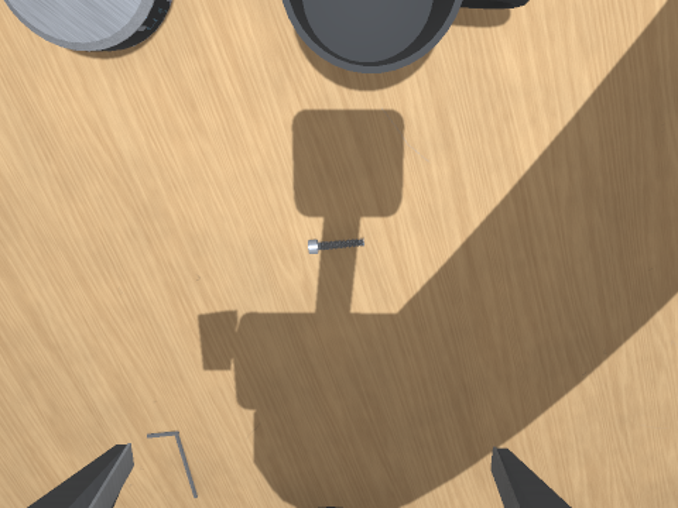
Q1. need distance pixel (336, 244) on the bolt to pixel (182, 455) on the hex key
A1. 21.1 centimeters

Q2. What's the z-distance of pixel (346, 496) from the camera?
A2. 42.2 centimeters

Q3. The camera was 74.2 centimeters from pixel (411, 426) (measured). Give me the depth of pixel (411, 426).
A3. 74.2 centimeters

